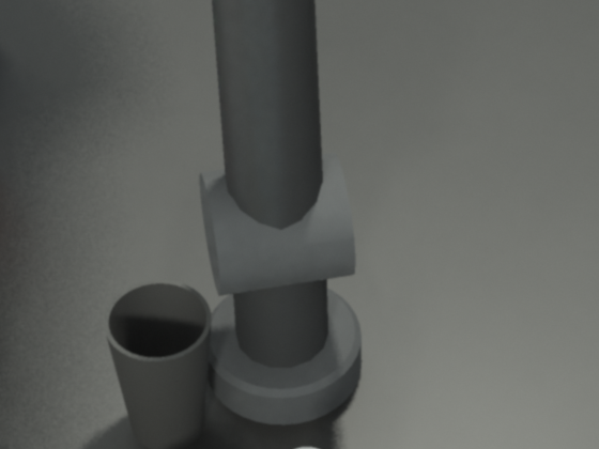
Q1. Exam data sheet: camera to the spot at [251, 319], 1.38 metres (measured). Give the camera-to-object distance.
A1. 1.38 metres

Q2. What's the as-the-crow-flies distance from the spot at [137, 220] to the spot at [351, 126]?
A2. Approximately 0.13 metres

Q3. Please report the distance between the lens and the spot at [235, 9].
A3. Approximately 1.24 metres

